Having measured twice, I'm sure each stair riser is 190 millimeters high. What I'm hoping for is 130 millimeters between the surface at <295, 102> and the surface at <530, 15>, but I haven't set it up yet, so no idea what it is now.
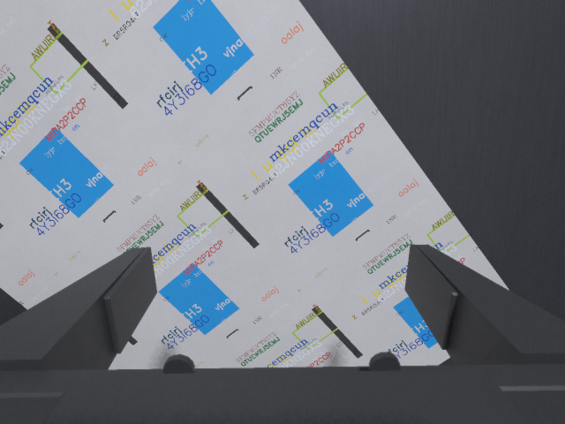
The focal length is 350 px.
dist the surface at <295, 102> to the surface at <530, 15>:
110 millimeters
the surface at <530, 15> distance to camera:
156 millimeters
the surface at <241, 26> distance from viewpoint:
154 millimeters
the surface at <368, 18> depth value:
155 millimeters
